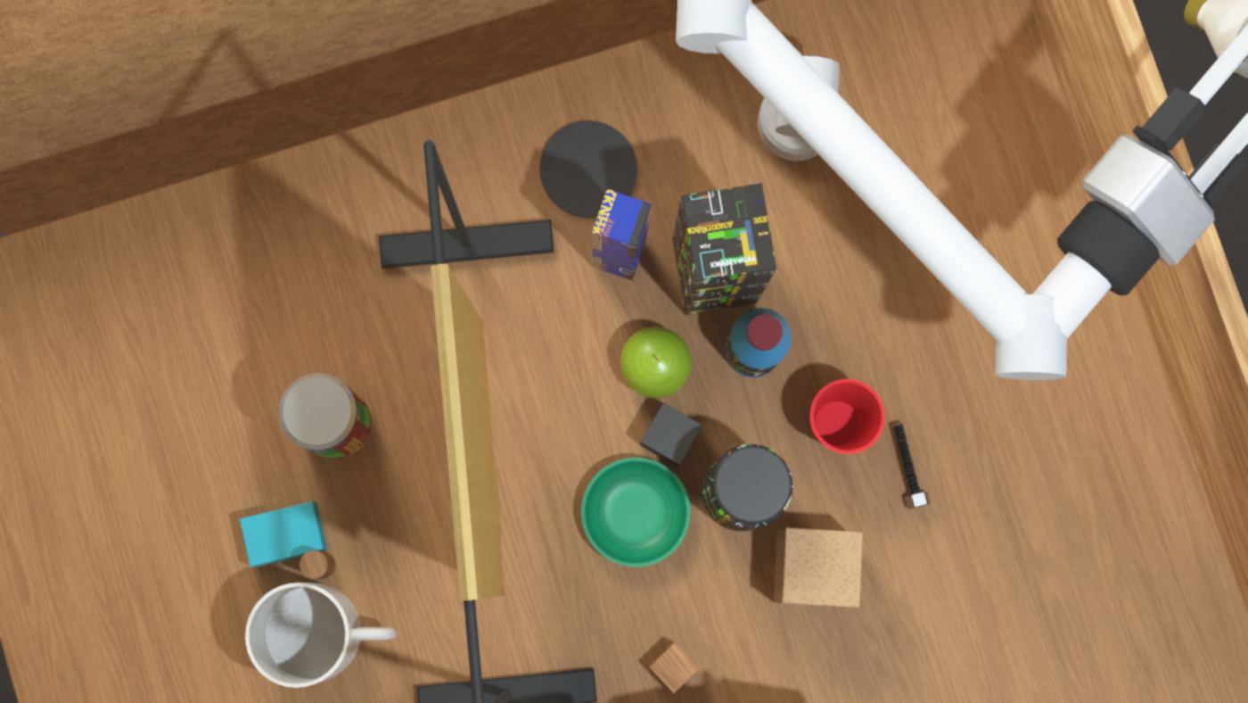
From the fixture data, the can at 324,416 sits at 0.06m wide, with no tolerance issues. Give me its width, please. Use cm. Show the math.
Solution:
Real size ≈ 6.0 cm (as stated)
Answer: 6.0 cm
